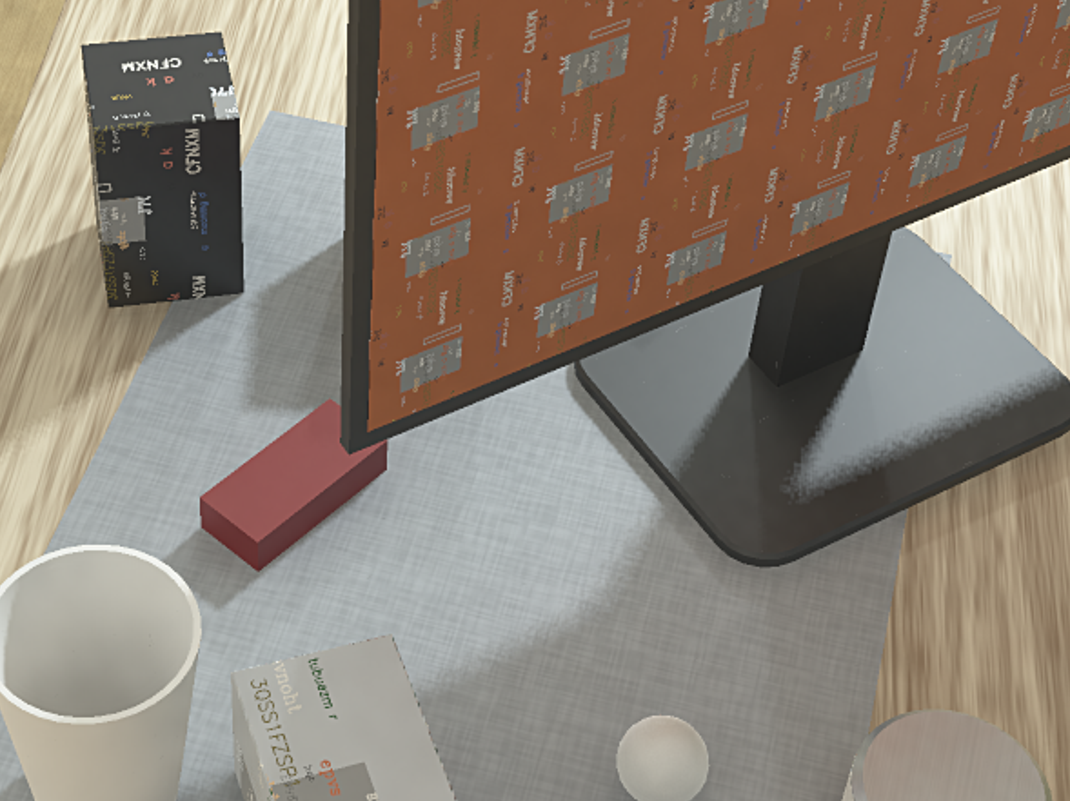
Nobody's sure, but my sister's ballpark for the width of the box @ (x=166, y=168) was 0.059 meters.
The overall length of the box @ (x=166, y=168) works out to 0.138 meters.
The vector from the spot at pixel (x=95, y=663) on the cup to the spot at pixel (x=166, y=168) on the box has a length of 0.272 meters.
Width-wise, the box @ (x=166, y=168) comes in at 0.074 meters.
